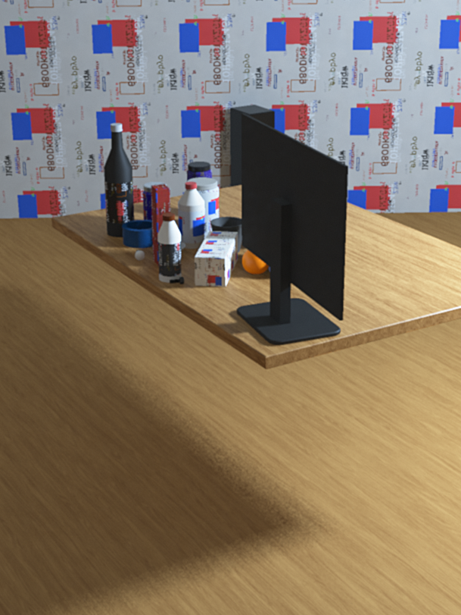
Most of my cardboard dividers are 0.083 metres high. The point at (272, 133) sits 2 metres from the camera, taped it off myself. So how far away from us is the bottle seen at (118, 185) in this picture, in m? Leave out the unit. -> 2.49
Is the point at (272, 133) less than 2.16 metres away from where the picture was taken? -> Yes
